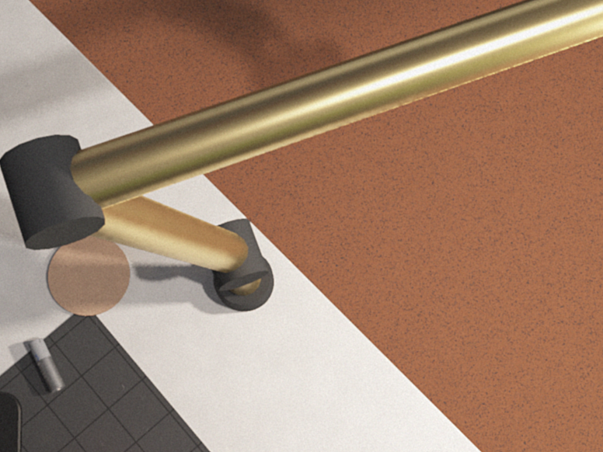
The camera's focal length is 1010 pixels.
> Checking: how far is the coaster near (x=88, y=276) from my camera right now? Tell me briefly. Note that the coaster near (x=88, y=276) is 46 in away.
Depth: 46 in.
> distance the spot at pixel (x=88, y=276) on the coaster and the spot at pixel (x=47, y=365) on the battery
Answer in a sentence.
It comes to 4.4 in.
